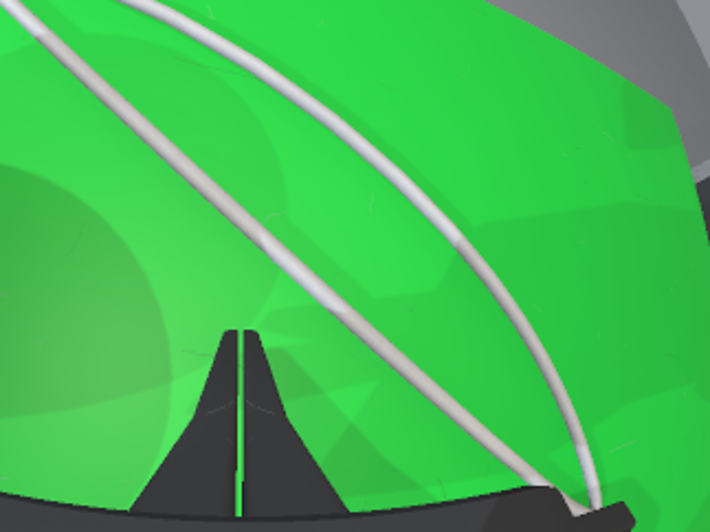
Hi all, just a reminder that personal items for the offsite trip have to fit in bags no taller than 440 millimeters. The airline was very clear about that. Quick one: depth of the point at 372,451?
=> Approximately 139 millimeters.
